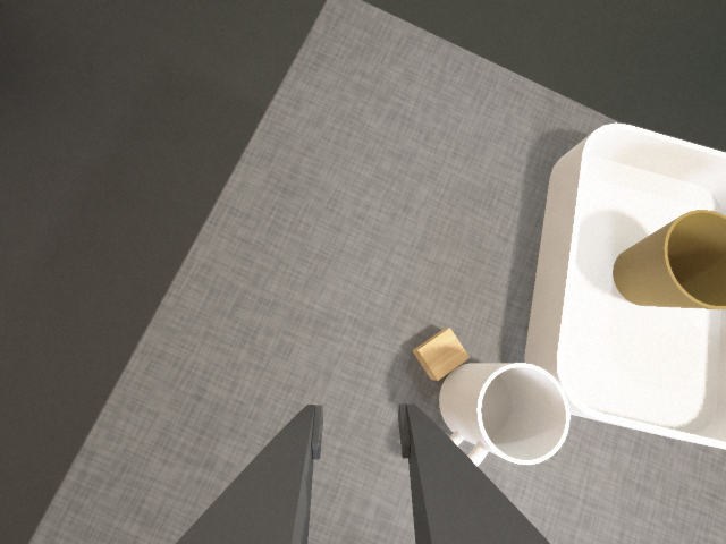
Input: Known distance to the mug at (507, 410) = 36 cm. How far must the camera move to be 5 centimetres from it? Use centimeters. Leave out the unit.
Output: 31
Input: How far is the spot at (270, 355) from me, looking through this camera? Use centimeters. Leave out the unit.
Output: 34.9
